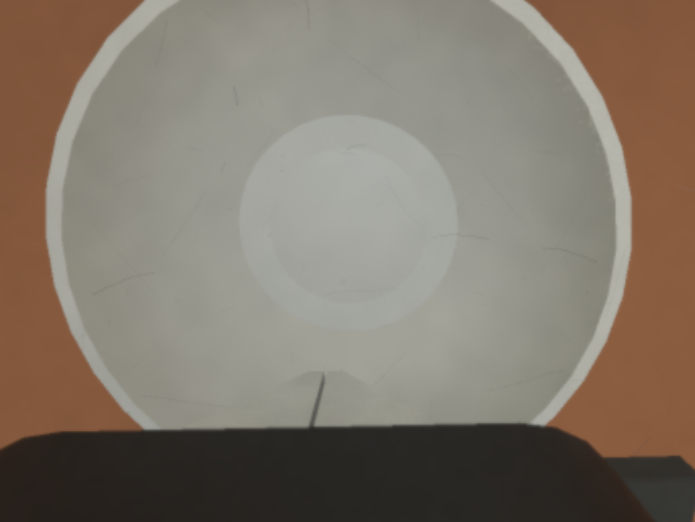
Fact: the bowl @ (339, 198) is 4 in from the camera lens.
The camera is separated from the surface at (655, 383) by 4 in.
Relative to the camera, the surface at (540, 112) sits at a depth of 3 in.
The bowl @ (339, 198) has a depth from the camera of 4 in.
